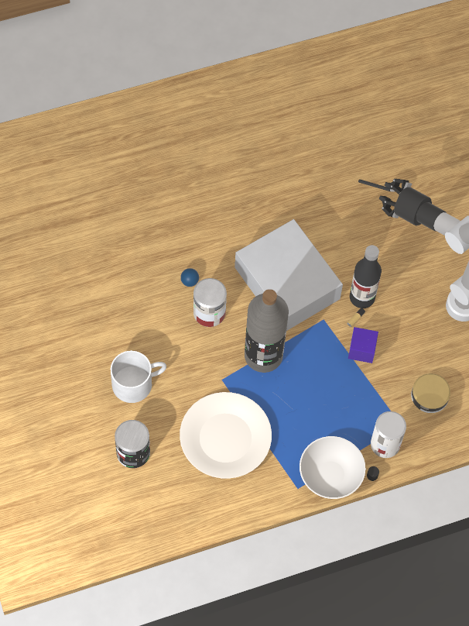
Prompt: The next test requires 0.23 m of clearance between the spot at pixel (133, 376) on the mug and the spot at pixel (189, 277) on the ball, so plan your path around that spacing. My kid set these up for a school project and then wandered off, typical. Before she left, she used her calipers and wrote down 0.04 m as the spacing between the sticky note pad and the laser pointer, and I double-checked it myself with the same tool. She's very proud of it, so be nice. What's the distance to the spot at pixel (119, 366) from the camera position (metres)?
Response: 3.82

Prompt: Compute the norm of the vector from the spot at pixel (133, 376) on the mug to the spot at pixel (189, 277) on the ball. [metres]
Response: 0.26

